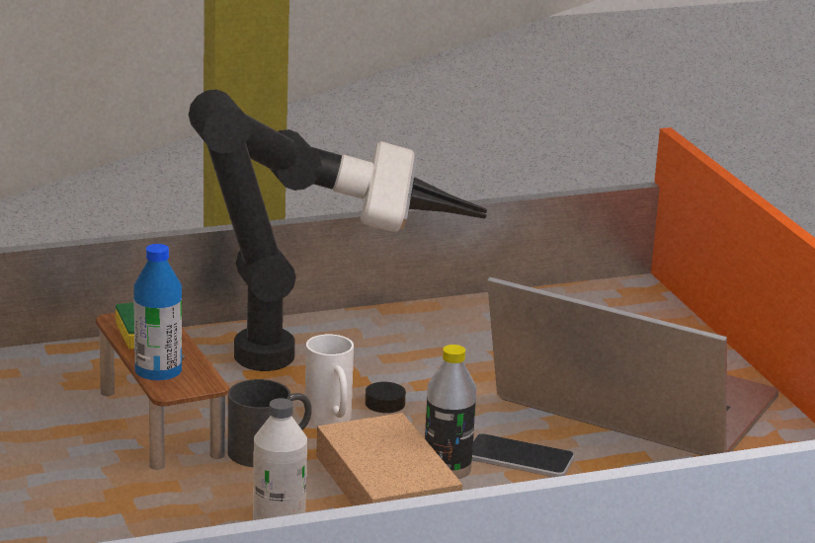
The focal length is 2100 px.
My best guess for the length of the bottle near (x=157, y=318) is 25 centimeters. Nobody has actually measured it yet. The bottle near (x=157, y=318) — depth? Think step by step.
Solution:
True size: about 18.7 cm
Opposite edges: (157, 244), (157, 379)
Size in the image = 379 - 244 = 135 px
Distance = focal length * true size / size in the image = 2100 * 18.7 / 135 = 290.9 cm
